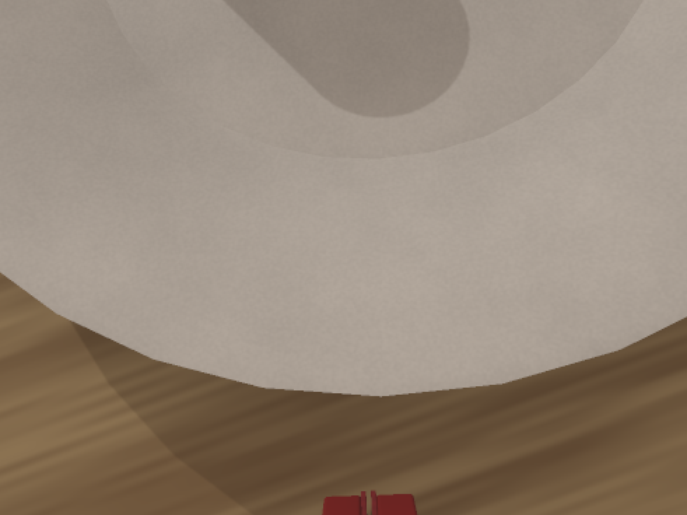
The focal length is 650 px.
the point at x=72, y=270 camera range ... 12 centimeters
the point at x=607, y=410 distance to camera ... 12 centimeters
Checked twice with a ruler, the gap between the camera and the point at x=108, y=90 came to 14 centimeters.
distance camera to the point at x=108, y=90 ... 14 centimeters
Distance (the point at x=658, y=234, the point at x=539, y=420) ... 4 centimeters
